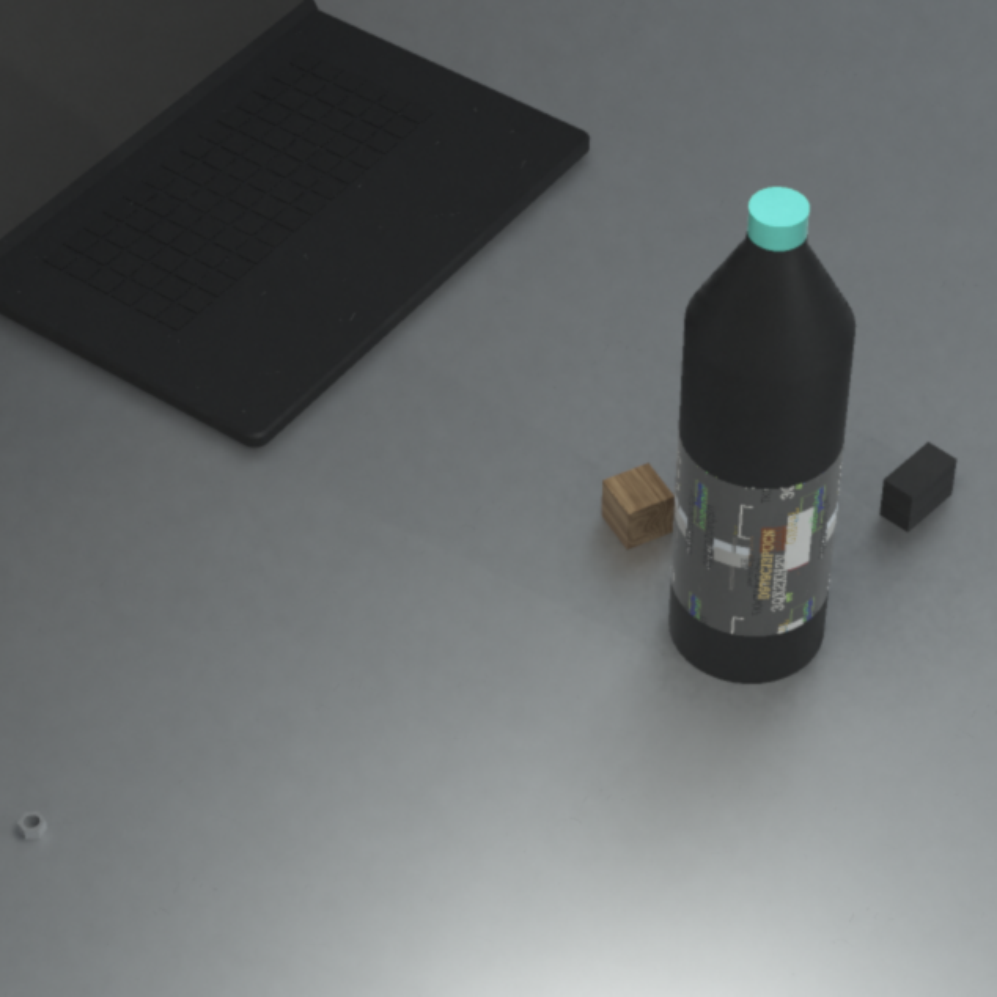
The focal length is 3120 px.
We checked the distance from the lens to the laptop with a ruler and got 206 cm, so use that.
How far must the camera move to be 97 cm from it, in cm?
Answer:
109 cm
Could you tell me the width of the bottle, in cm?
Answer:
about 9 cm
